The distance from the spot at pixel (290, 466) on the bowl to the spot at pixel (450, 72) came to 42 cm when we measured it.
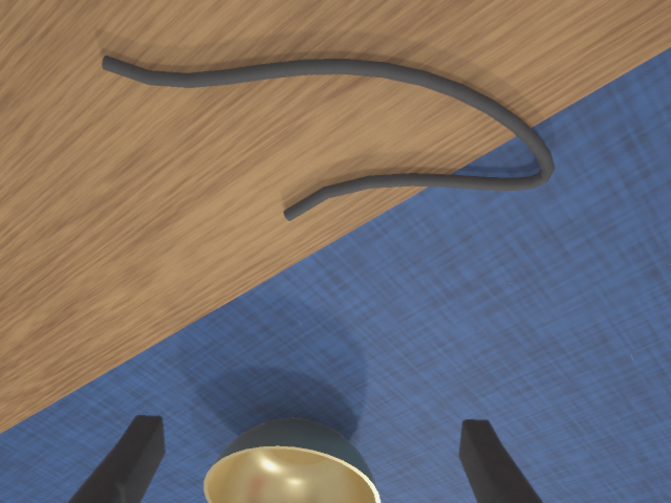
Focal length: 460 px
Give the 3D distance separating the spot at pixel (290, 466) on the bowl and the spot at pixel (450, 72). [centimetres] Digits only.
42

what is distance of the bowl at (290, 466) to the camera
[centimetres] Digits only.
49.4

